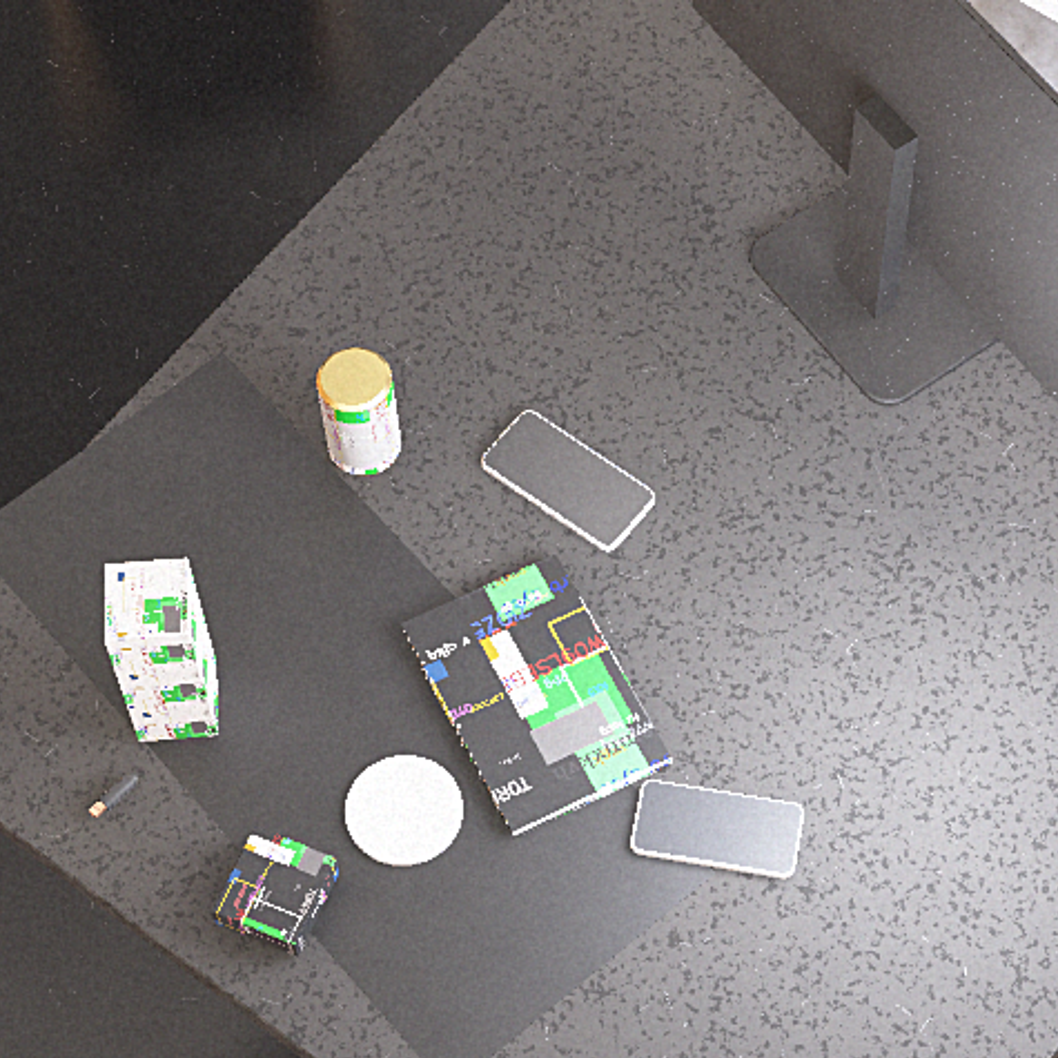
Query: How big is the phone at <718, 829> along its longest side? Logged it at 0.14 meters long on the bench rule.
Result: 0.14 meters
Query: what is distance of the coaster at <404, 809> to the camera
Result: Approx. 2.72 meters
